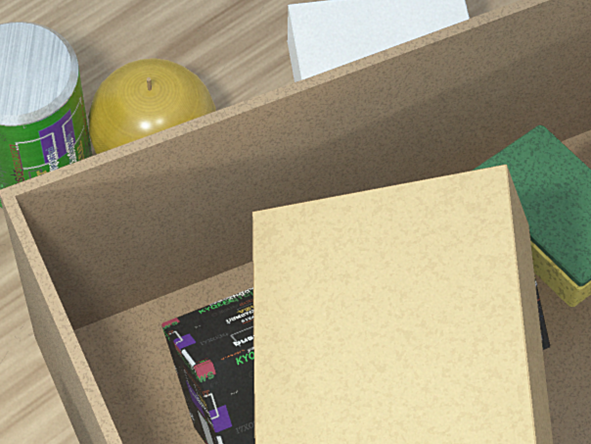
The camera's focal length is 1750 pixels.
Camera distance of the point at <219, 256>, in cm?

105.9 cm.

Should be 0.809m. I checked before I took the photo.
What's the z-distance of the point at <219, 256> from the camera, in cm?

80.9 cm.

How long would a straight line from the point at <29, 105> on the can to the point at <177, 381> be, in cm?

14.1 cm.

